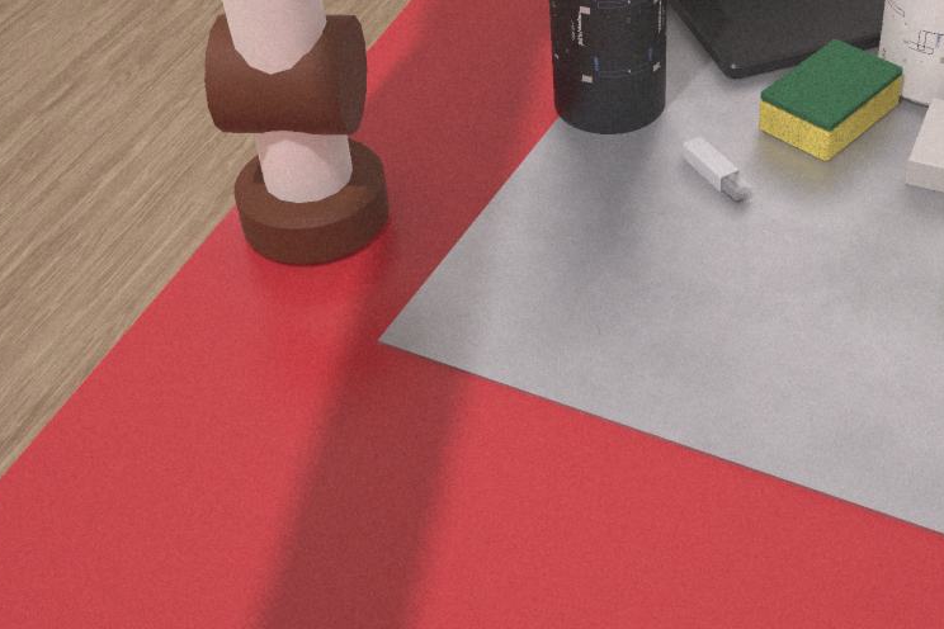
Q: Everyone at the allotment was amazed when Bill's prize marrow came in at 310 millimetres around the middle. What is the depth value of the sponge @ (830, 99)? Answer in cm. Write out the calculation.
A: Real size ≈ 6.3 cm
Edge pixels: (801, 62), (860, 134)
Size in pixels = √((860 - 801)² + (134 - 62)²) = 93 px
Focal length ≈ 1360 px
Distance from the camera = focal length · real size / size in pixels = 1360 · 6.3 / 93 = 92.1 cm
